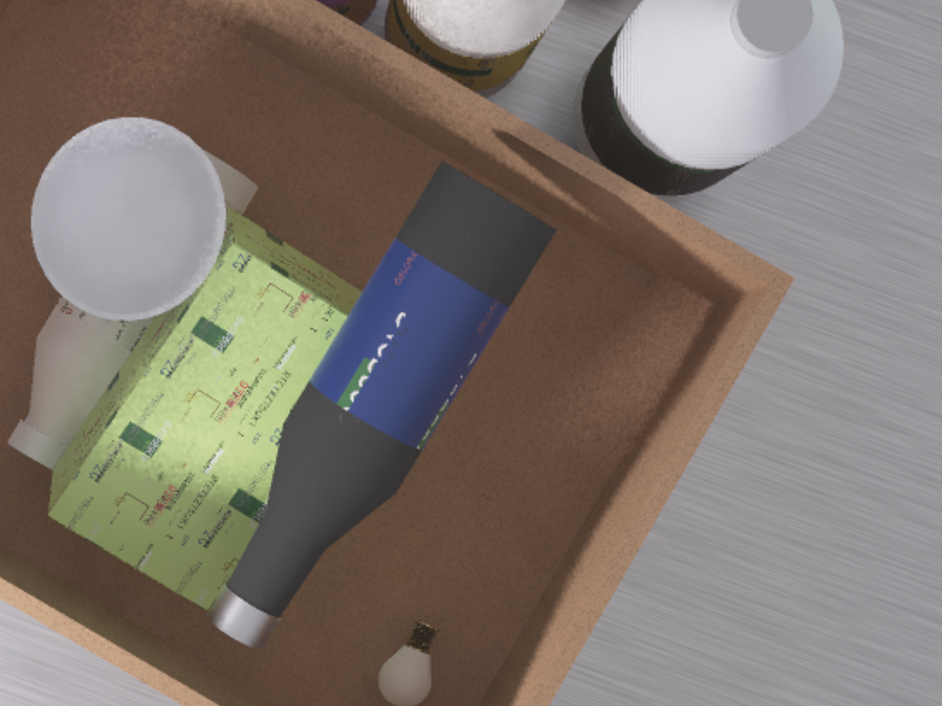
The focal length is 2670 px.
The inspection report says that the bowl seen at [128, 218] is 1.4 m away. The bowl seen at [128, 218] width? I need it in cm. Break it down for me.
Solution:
Depth = 140.0 cm (as stated)
Edge pixels: (31, 219), (225, 219)
Size in pixels = 225 − 31 = 194 px
Real size = depth × size in pixels / focal length = 140.0 × 194 / 2670 = 10.2 cm
